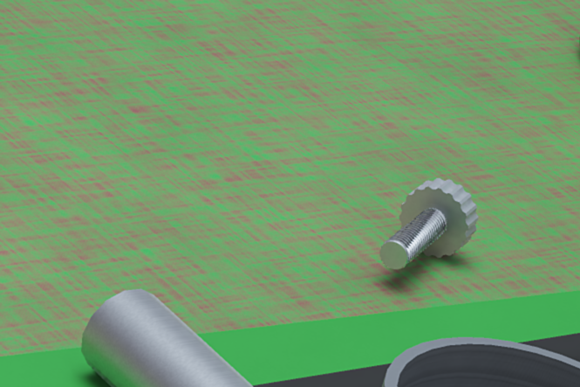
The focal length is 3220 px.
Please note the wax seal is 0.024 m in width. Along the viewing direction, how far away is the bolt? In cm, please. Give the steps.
True size ≈ 2.3 cm
Endpoints: (402, 203), (452, 253)
Apparent size = sqrt((452 - 402)^2 + (253 - 203)^2) = 71 px
Distance = focal length * true size / apparent size = 3220 * 2.3 / 71 = 104.3 cm
